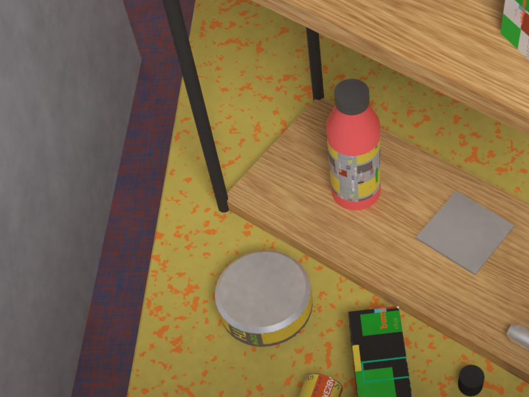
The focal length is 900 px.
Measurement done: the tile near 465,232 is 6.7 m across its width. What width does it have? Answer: 6.7 m can't be right. It looks like about 6.7 centimetres.
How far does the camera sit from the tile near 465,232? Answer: Roughly 85.8 centimetres.
